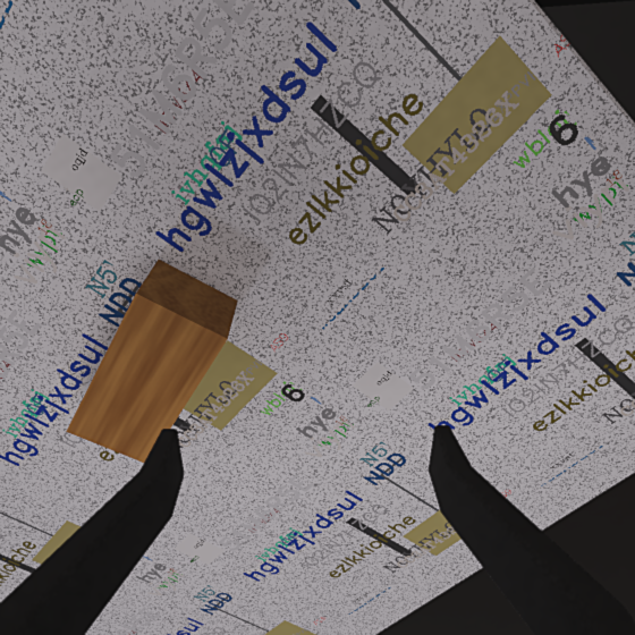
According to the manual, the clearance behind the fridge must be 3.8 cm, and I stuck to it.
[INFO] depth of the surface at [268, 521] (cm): 38.8
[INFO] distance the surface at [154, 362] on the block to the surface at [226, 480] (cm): 14
